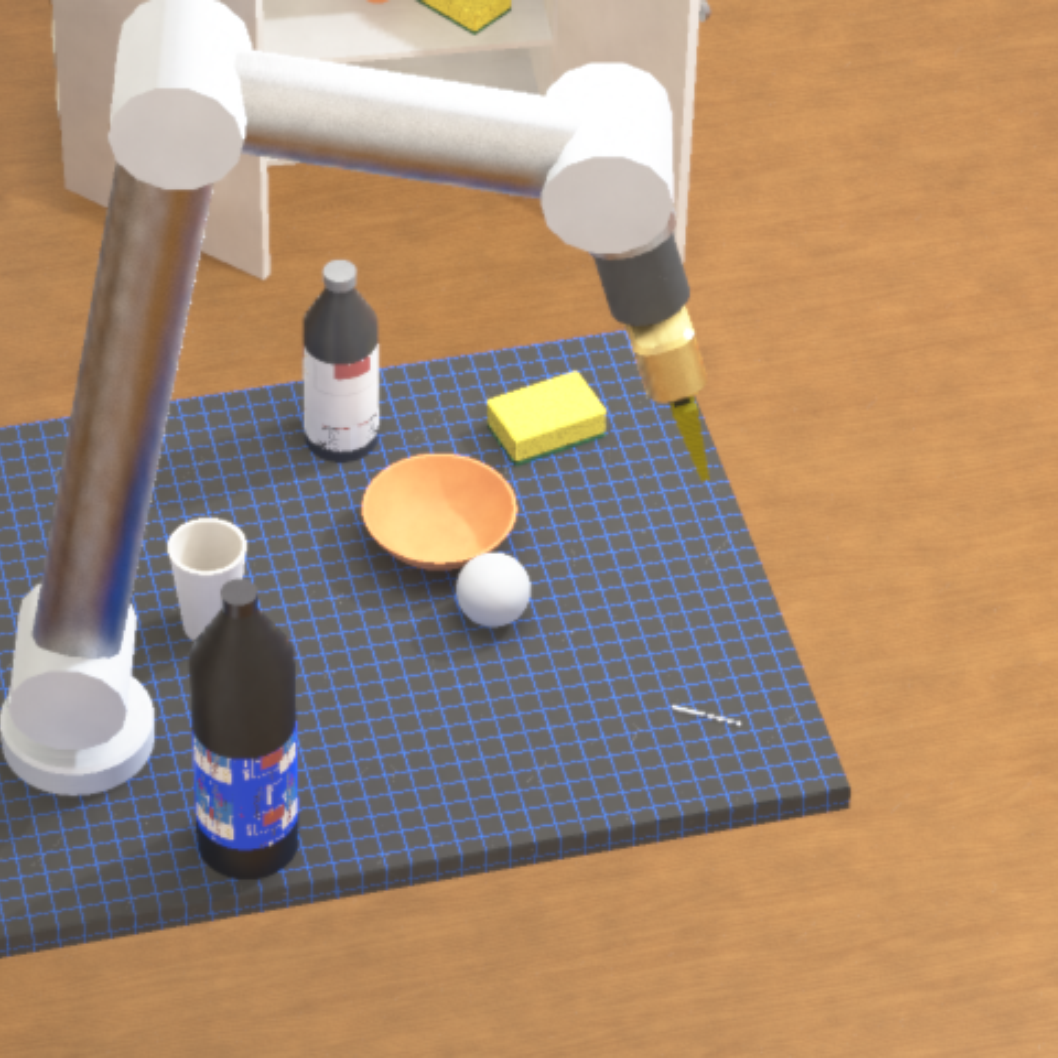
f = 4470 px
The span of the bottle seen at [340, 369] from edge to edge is 0.07 meters.
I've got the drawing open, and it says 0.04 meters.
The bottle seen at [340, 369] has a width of 0.04 meters.
